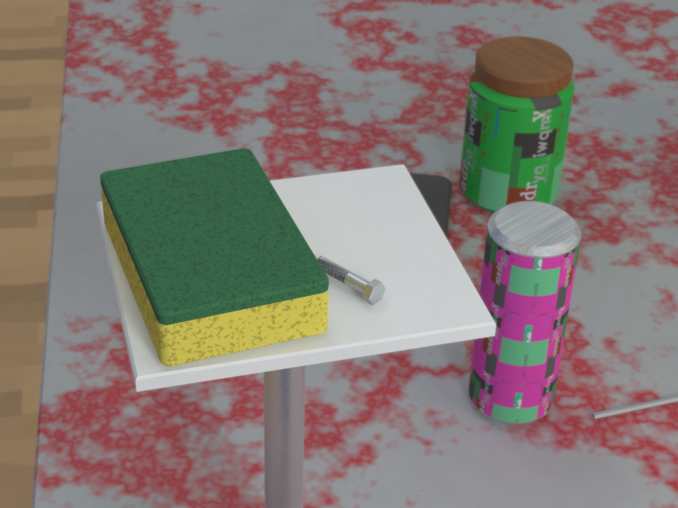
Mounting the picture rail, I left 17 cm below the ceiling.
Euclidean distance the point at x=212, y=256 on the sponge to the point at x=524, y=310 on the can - 27.4 cm.
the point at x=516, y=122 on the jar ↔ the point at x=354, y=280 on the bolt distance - 41.7 cm.
